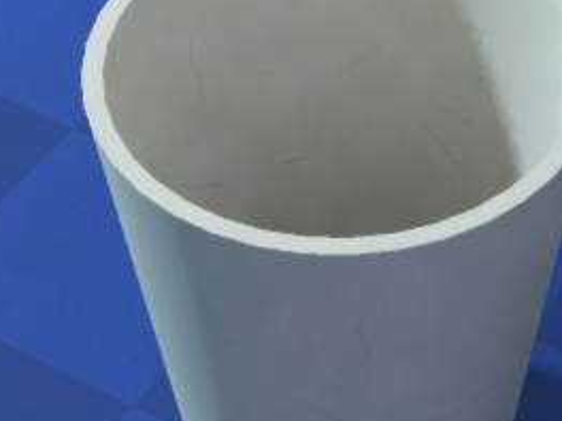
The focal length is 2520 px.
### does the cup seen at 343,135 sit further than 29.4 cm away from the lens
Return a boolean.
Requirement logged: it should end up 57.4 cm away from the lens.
true

